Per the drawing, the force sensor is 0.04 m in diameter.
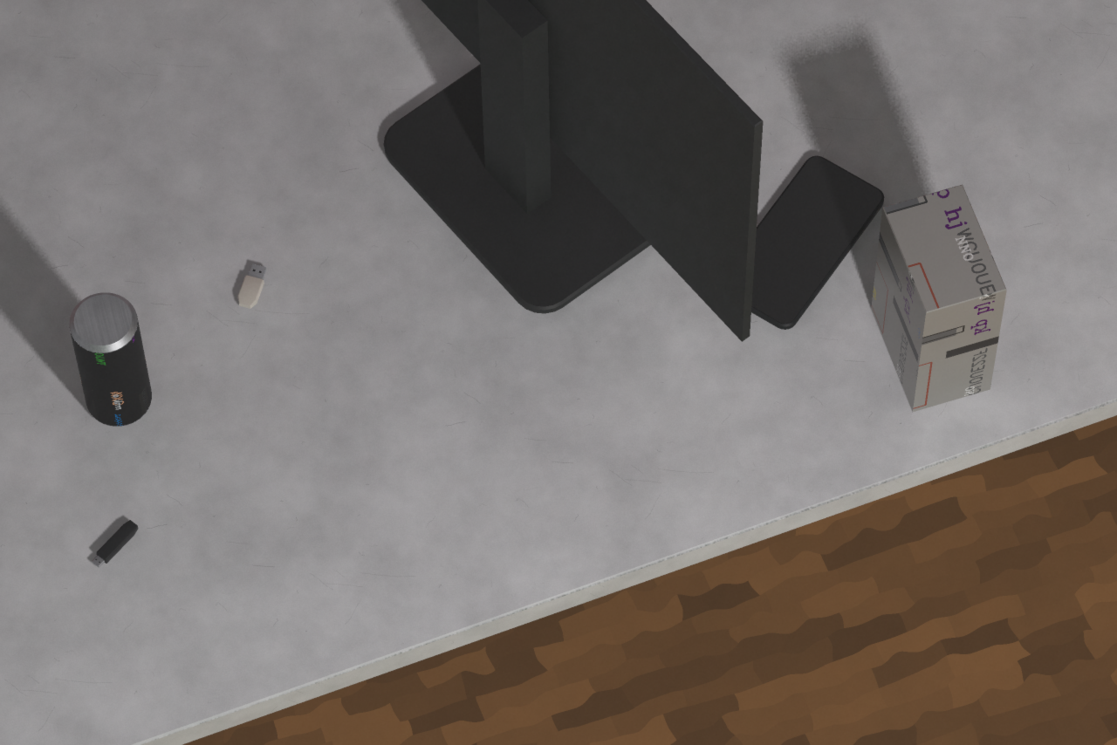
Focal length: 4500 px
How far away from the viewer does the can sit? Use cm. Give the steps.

Physical size ≈ 5.2 cm
Edge pixels: (77, 366), (143, 352)
Apparent size = √((143 - 77)² + (366 - 352)²) = 67 px
Depth = focal length × physical size / apparent size = 4500 × 5.2 / 67 = 349.3 cm
